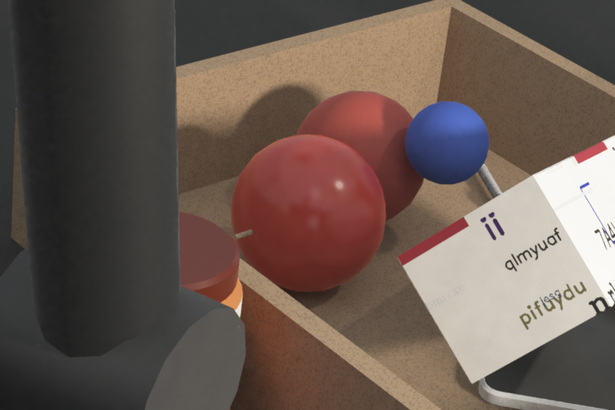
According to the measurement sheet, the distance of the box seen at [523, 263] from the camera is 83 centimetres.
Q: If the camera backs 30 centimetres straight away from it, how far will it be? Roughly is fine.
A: 113 centimetres.
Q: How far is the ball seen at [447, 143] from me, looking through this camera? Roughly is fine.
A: 97 centimetres.
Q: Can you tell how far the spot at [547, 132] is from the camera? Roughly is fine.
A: 109 centimetres.
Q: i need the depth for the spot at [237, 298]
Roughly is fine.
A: 81 centimetres.
